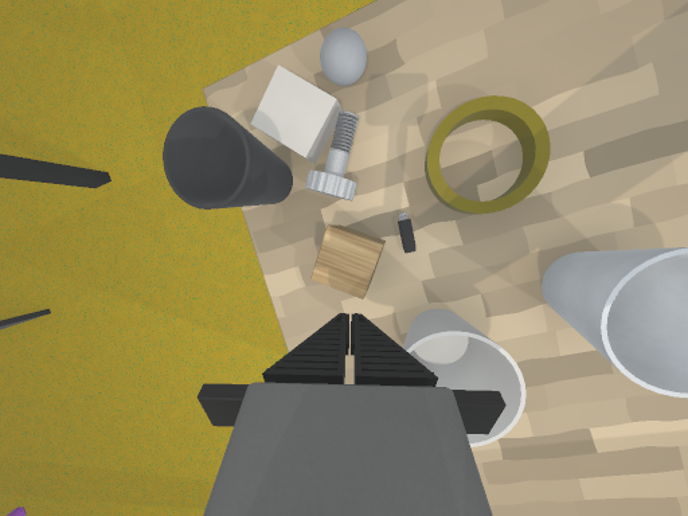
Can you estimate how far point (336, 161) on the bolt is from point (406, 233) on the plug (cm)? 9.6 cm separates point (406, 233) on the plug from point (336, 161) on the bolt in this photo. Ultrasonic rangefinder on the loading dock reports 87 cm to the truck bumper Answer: 9.6
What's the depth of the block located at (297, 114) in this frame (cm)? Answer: 25
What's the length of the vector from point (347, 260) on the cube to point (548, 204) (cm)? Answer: 19.2
